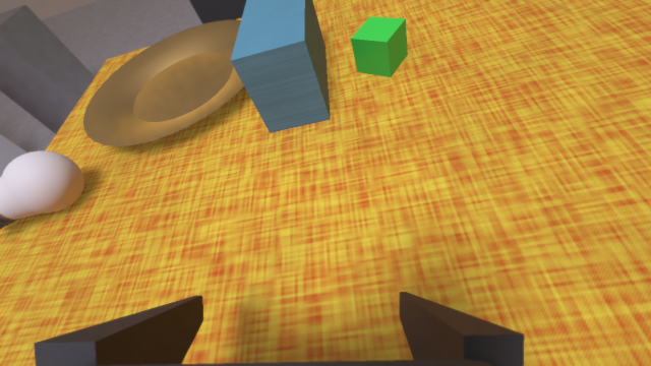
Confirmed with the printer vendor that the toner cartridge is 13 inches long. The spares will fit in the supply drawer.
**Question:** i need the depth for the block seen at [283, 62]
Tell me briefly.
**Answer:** Along the camera's viewing axis, the block seen at [283, 62] is 7.4 inches out.

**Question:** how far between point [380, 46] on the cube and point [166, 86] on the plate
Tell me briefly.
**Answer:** Between point [380, 46] on the cube and point [166, 86] on the plate, the distance is 8.3 inches.

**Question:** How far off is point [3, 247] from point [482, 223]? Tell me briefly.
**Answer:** A string stretched from point [482, 223] to point [3, 247] would measure 12.6 inches.

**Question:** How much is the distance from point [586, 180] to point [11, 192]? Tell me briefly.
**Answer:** A straight line from point [586, 180] to point [11, 192] would be 13.1 inches long.

